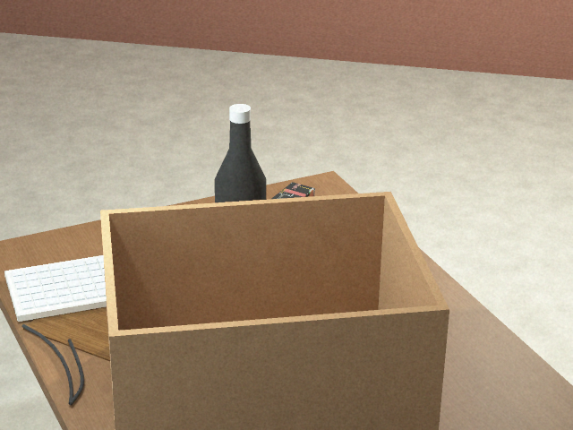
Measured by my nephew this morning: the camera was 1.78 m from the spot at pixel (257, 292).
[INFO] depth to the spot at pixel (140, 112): 3.97 m
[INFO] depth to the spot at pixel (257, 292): 1.78 m
